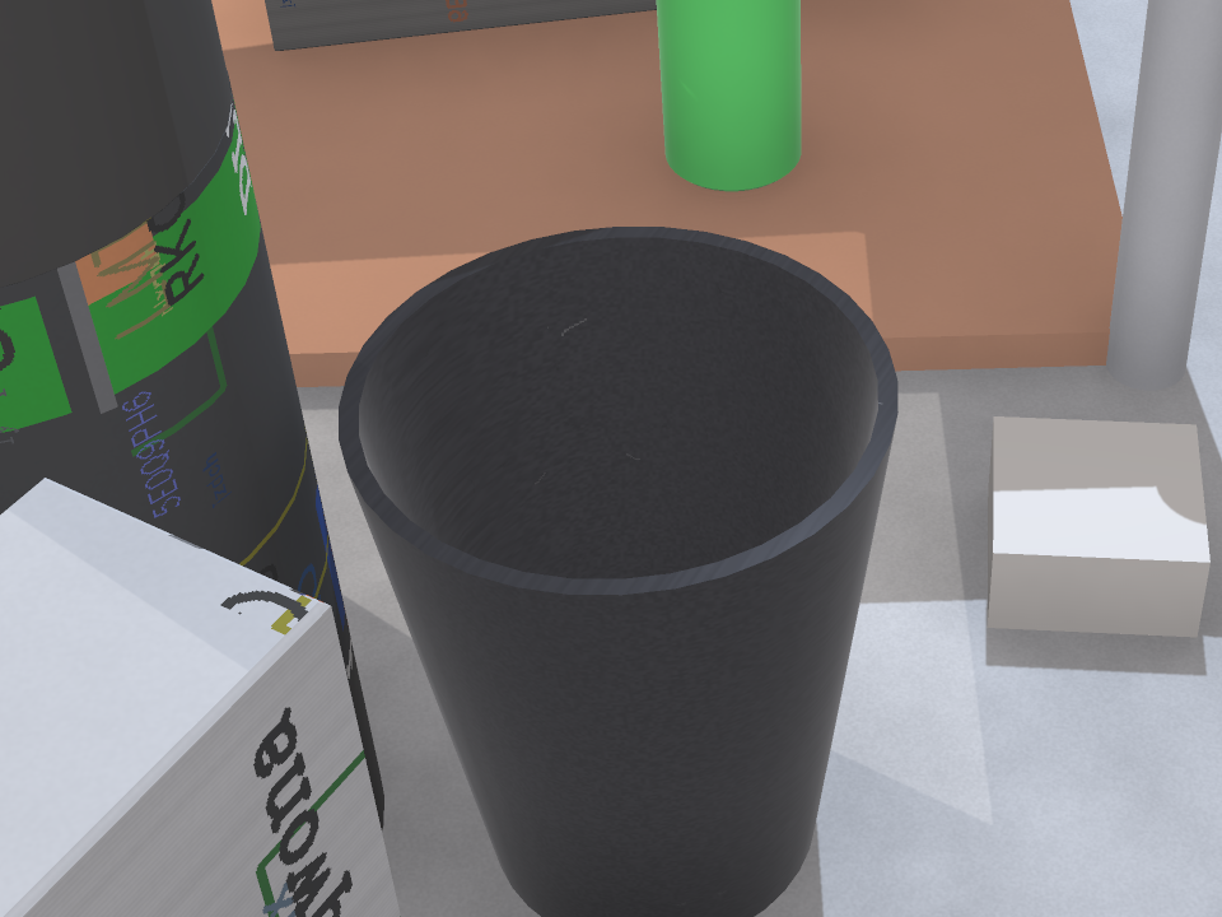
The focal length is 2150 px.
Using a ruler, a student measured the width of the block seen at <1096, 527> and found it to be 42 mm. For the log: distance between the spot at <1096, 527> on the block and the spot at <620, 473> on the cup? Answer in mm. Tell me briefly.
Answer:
97 mm
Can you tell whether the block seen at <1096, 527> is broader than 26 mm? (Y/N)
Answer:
Y.
